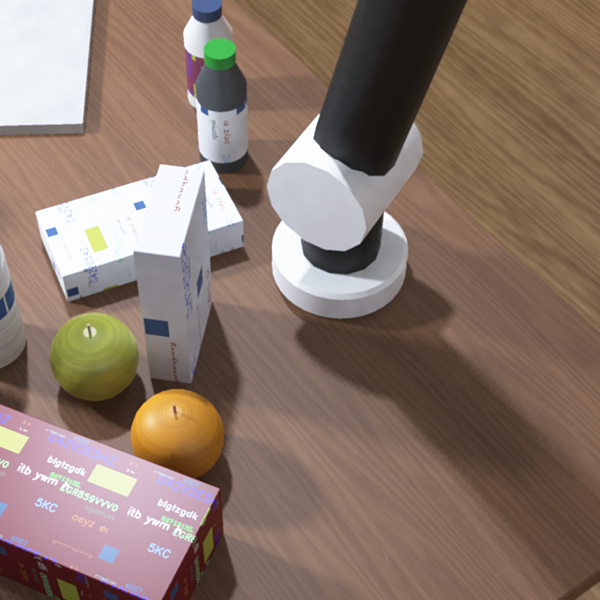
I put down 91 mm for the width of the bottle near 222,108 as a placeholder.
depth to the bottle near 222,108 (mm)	1152
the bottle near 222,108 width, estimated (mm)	49
